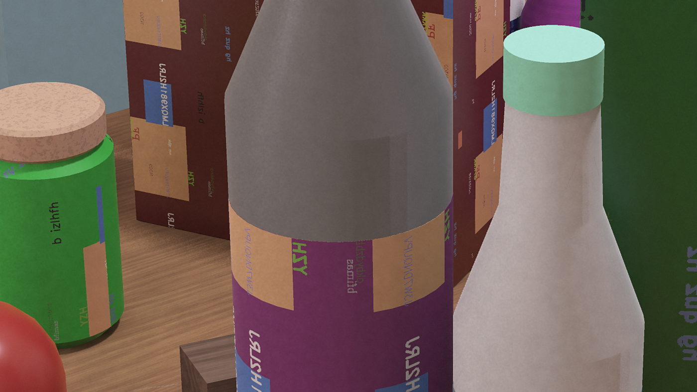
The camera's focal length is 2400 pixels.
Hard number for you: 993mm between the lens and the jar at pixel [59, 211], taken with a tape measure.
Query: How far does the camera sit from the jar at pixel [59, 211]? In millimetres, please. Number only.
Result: 993
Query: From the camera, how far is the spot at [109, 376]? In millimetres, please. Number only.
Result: 1004
